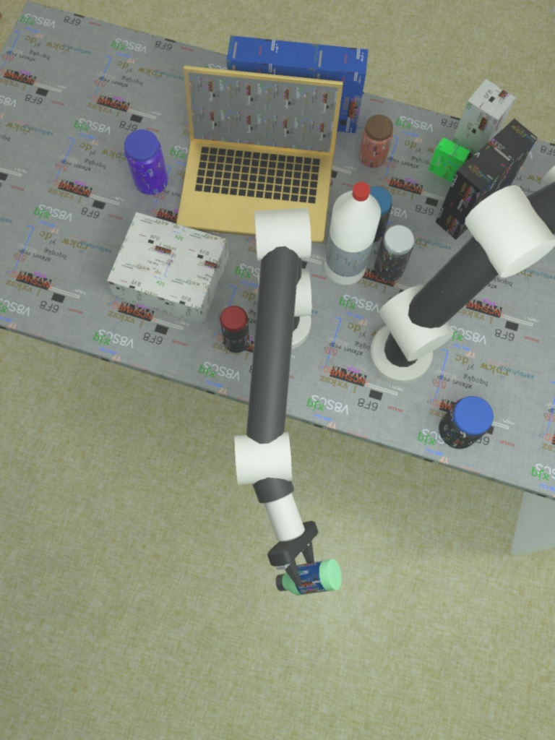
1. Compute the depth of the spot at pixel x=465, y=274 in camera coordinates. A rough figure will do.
~4 ft
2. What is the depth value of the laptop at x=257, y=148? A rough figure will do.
~6 ft
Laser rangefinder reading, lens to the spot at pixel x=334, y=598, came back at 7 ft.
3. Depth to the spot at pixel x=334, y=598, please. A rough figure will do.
7 ft
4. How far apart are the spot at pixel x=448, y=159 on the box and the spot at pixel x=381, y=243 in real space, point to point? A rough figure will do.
~1 ft
